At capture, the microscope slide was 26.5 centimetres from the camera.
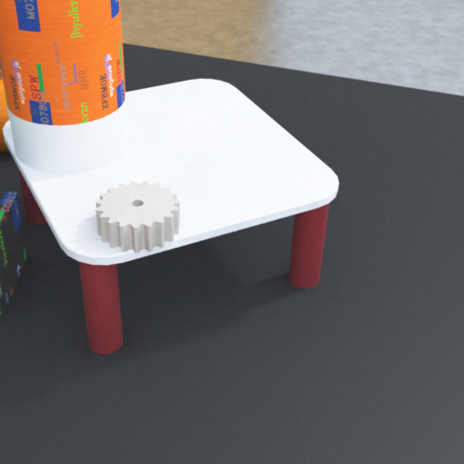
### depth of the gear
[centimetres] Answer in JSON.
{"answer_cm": 46.5}

